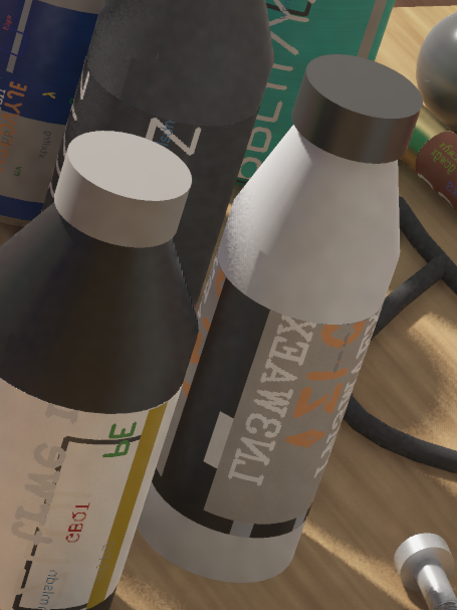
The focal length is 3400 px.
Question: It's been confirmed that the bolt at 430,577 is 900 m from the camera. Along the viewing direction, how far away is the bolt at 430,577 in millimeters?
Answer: 900 m can't be right. It looks like about 896 mm.

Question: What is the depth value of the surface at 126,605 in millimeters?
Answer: ~867 mm.

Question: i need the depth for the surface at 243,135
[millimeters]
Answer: ~933 mm.

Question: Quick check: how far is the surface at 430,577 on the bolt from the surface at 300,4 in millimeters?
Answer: ~211 mm.

